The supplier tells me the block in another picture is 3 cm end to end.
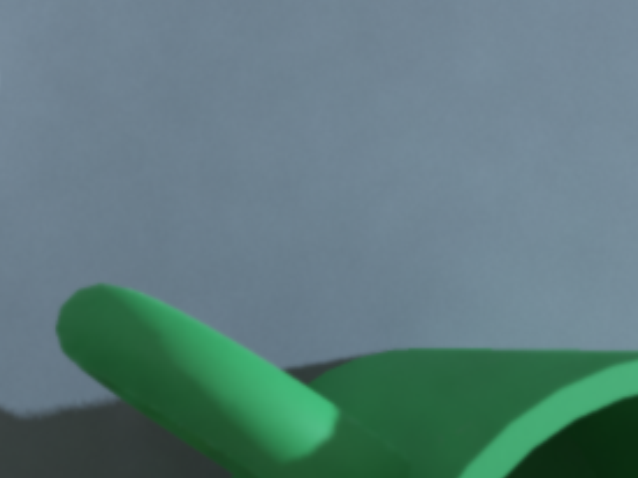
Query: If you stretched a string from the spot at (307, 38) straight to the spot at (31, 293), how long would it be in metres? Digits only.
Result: 0.058
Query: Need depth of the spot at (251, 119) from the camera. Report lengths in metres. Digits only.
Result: 0.219
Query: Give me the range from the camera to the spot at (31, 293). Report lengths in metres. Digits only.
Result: 0.209
